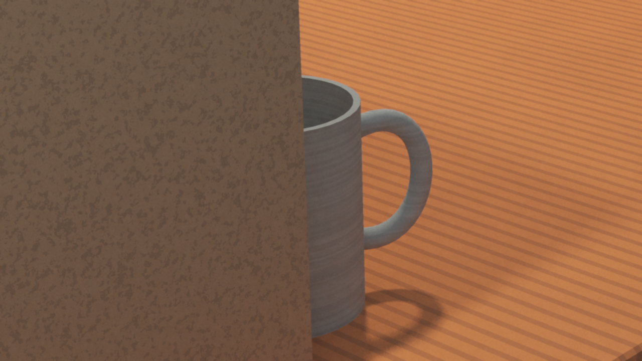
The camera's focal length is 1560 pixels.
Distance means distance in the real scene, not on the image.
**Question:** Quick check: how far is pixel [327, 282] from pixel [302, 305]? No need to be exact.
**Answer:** 6cm.

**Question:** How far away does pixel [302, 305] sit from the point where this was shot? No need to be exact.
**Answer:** 60cm.

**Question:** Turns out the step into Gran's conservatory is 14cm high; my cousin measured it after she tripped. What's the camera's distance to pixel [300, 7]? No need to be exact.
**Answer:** 113cm.

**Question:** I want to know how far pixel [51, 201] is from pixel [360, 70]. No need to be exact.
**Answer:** 50cm.

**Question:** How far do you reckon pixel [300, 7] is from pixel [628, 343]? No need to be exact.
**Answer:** 54cm.

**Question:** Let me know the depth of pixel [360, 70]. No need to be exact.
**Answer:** 99cm.

